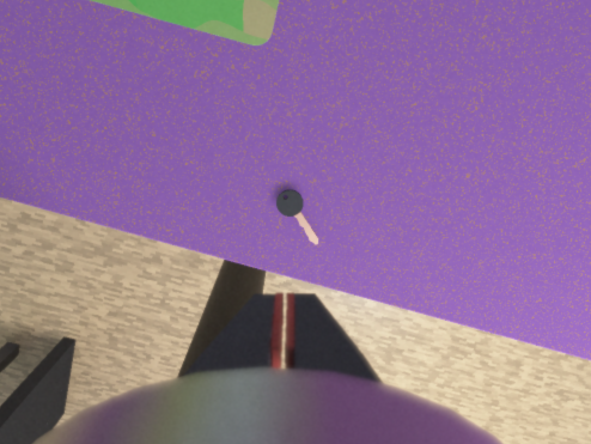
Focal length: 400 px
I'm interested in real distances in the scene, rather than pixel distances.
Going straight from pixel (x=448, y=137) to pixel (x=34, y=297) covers 1470 mm.
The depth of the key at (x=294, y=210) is 310 mm.
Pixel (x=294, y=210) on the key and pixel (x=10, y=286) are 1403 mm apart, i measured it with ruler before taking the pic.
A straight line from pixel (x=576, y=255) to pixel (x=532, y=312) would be 60 mm long.
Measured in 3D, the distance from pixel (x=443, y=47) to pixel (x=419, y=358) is 1347 mm.
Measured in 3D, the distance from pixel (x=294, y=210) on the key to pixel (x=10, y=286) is 1403 mm.
